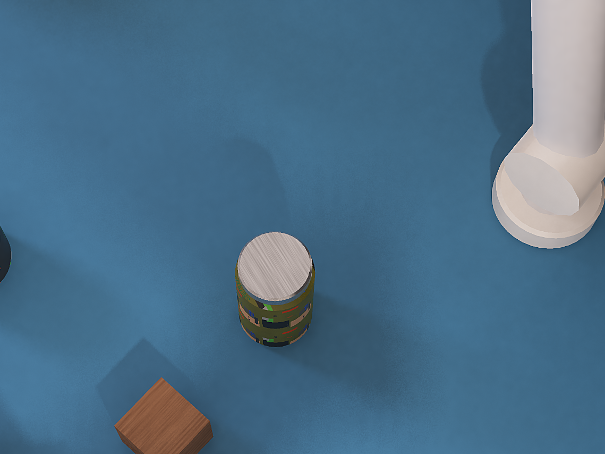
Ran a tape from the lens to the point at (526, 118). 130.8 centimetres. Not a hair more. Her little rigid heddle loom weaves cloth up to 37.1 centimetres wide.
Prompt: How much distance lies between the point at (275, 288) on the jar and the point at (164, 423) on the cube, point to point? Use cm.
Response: Around 16 centimetres.

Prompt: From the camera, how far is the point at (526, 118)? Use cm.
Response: 130.8 centimetres.

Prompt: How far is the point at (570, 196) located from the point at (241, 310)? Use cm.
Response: Around 31.7 centimetres.

